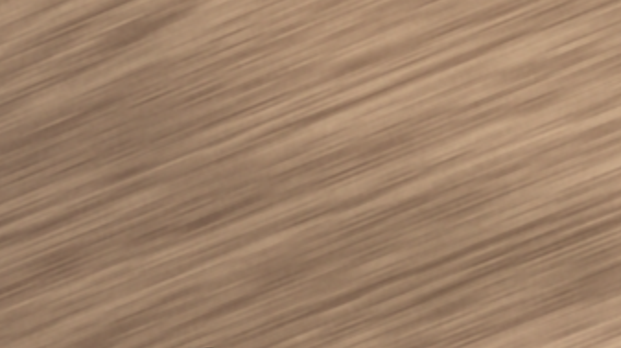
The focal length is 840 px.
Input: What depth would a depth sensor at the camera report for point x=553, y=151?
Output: Maybe 215 mm.
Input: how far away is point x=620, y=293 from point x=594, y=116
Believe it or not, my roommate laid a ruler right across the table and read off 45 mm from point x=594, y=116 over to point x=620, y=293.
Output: From what you told me, 45 mm.
